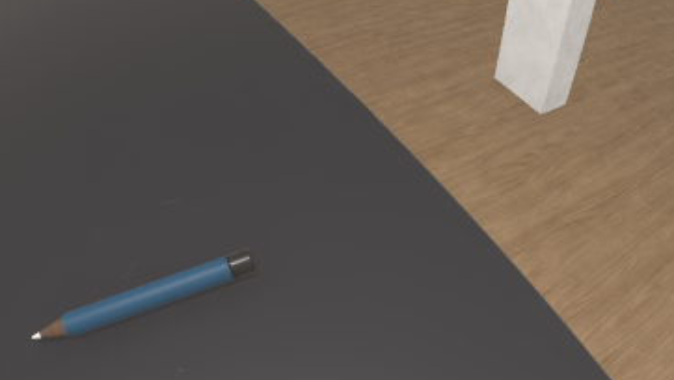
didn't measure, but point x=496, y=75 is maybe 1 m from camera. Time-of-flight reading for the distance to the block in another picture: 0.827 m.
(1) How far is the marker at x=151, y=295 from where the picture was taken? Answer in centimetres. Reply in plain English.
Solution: The camera is 20.4 cm from the marker at x=151, y=295.
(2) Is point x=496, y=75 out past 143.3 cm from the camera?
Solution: Yes
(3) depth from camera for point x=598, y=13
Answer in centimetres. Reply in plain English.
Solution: Roughly 211.3 cm from the viewpoint.
